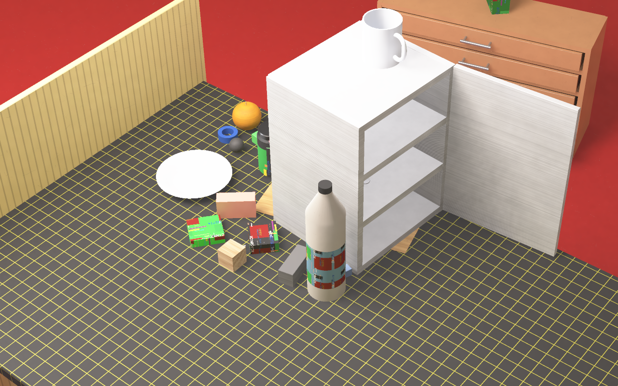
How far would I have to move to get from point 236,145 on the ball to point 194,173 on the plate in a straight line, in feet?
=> 0.4
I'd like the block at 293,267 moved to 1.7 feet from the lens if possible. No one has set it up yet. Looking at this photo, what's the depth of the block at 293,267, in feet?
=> 8.6
